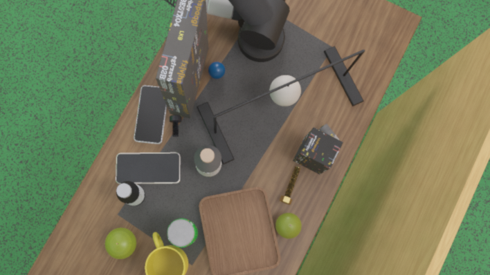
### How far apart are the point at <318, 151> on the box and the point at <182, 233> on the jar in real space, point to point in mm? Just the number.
347

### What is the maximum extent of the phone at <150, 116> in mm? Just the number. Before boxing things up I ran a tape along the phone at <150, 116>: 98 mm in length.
98

